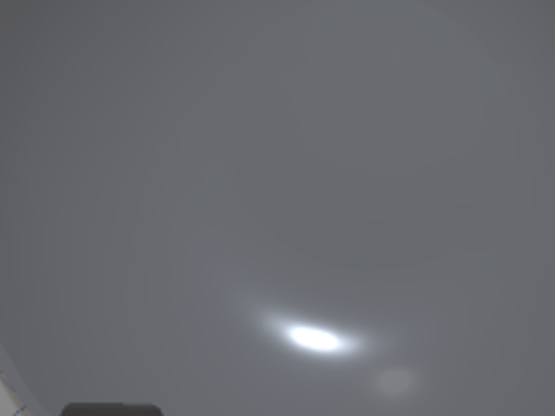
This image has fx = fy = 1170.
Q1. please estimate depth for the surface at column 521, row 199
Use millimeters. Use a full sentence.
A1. The scene depth at the surface at column 521, row 199 is 280 mm.

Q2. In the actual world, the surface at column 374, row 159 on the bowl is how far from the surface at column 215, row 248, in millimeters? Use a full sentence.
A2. A string stretched from the surface at column 374, row 159 on the bowl to the surface at column 215, row 248 would measure 45 mm.

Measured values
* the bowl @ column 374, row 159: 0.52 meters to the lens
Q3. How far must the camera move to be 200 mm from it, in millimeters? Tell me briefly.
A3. That would be 320 mm.

